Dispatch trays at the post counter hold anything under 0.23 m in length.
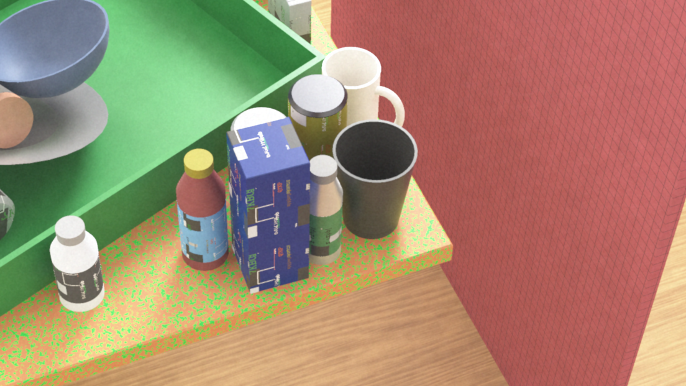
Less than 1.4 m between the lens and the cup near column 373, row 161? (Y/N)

N

